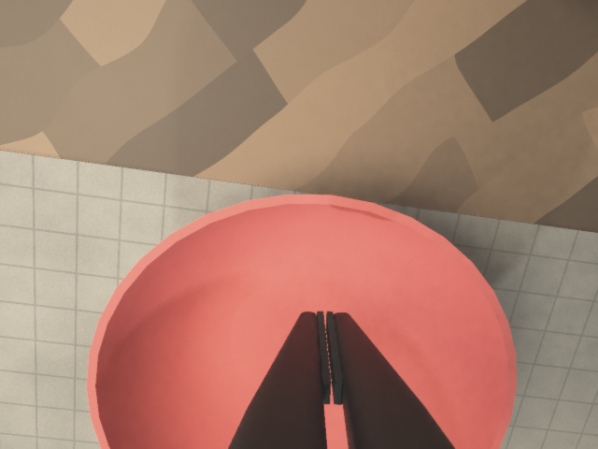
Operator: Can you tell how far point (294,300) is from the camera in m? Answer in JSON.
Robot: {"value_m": 0.204}
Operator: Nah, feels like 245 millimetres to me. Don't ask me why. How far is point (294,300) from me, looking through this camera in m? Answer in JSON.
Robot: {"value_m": 0.204}
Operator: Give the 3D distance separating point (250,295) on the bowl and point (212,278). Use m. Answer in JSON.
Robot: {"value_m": 0.019}
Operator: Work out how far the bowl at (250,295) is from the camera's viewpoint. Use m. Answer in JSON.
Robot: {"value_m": 0.203}
